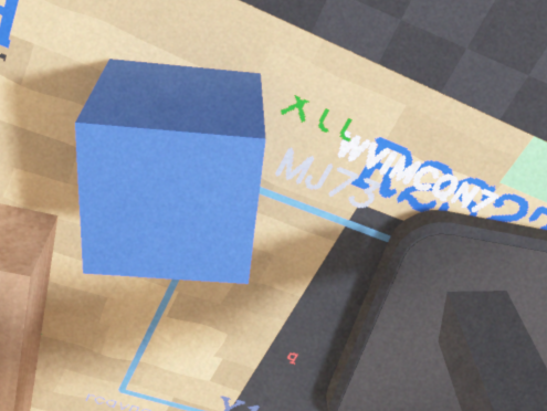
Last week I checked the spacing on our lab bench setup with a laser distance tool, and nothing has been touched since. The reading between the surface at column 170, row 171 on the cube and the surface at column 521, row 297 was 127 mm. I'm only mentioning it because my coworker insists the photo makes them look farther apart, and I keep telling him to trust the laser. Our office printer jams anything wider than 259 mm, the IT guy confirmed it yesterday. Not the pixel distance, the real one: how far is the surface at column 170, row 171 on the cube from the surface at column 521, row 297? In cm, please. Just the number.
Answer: 12.7
